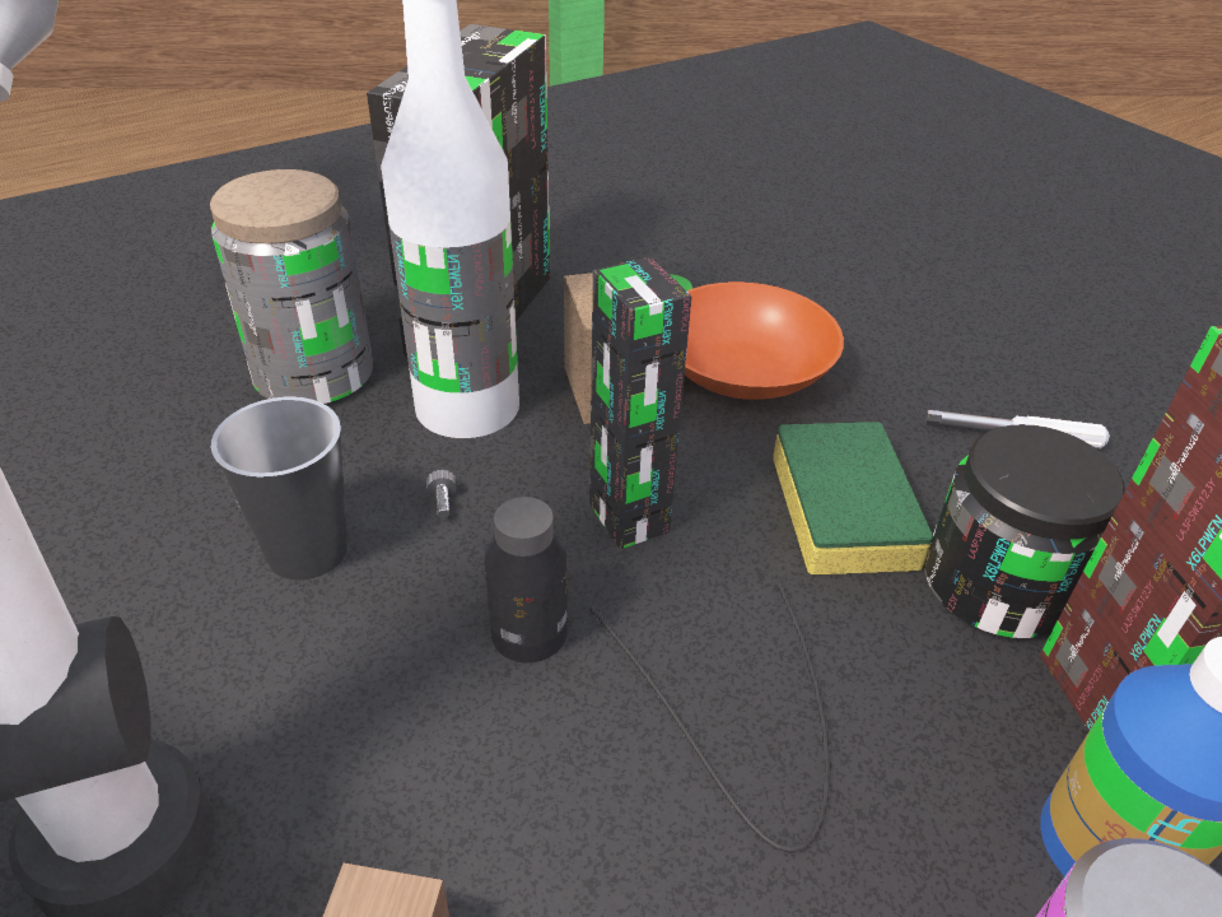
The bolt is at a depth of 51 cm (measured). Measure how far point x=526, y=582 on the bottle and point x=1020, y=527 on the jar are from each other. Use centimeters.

About 21.5 cm.

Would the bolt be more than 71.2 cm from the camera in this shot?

No.

